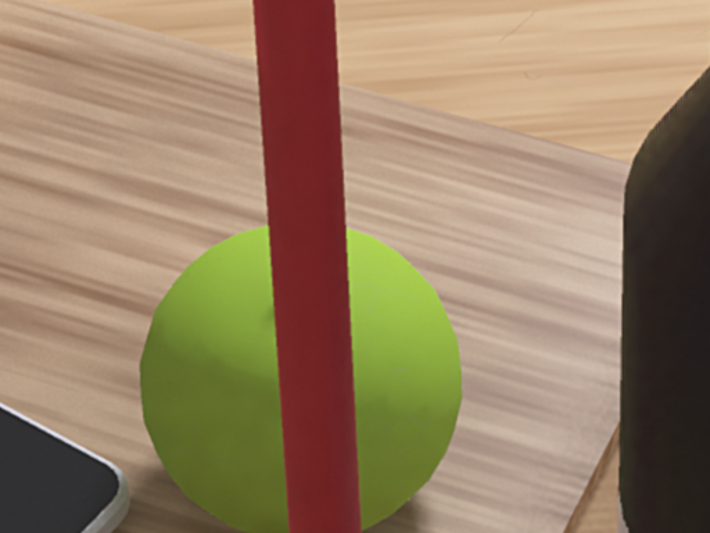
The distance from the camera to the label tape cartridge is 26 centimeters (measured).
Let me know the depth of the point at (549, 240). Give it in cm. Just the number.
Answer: 111
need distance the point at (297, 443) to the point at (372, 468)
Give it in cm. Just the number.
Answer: 18
